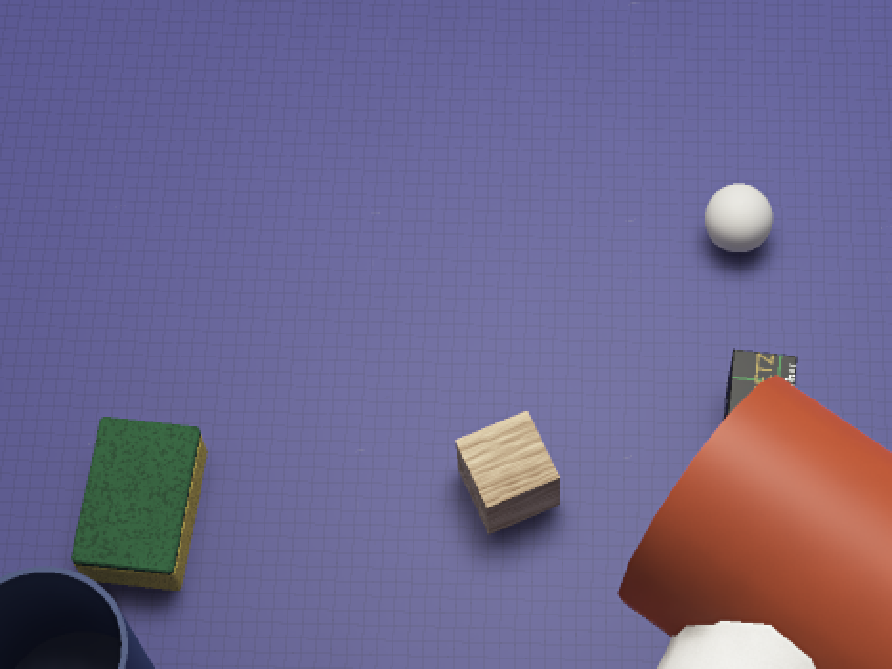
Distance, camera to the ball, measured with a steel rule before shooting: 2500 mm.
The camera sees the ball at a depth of 2500 mm.
